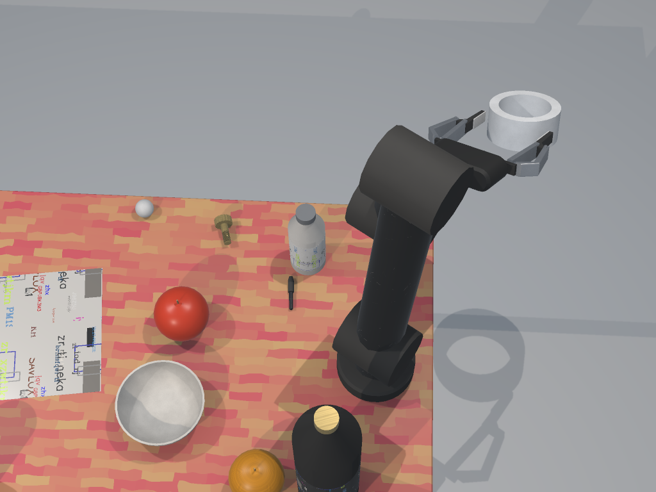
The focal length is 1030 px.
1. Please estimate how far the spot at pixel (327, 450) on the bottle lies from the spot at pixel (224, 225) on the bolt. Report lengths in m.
0.54 m.
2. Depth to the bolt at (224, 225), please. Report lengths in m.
1.67 m.
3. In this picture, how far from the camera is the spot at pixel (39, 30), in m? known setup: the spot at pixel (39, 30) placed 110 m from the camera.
Roughly 2.66 m. The 110 m figure must have the wrong number or unit.
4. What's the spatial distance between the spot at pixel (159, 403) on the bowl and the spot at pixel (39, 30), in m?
1.45 m.
